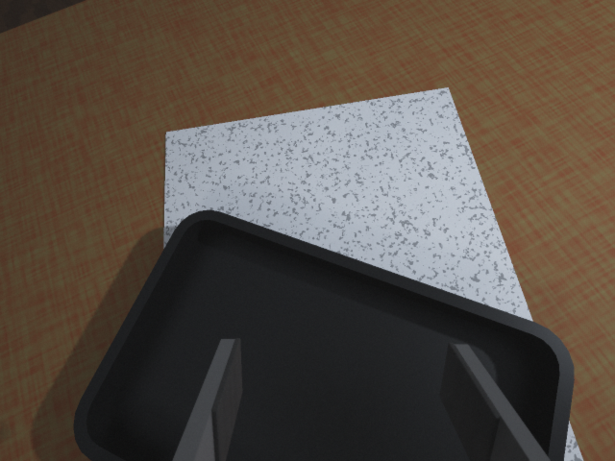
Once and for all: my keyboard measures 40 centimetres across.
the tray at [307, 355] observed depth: 20.9 centimetres.
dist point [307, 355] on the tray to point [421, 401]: 6.8 centimetres.
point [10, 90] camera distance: 31.2 centimetres.
